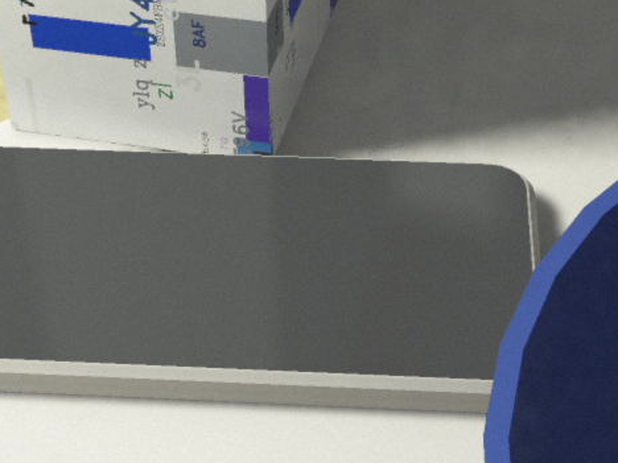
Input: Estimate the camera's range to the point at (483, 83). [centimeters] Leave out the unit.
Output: 34.5
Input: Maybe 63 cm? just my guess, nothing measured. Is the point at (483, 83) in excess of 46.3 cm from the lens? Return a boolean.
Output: false
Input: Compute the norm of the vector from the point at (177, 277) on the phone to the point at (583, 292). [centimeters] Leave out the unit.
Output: 10.1
